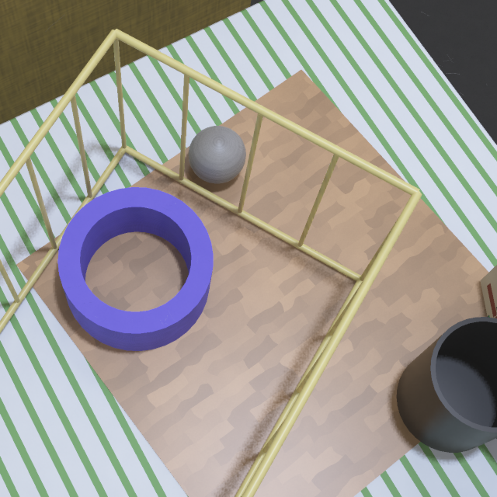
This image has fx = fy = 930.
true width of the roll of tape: 10.5 cm.
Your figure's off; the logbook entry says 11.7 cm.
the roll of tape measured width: 11.7 cm.
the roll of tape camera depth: 74.4 cm.
